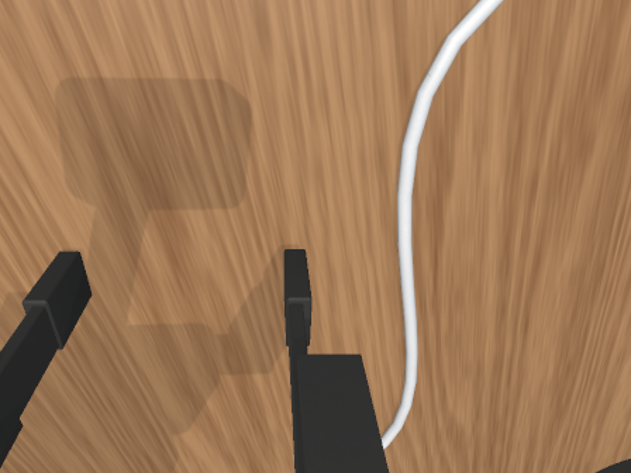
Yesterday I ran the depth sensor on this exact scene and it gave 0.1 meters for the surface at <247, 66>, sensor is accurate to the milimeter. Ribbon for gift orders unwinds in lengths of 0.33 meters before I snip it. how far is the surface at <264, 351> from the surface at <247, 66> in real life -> 0.09 meters
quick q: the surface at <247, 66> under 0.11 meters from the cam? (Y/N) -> Y
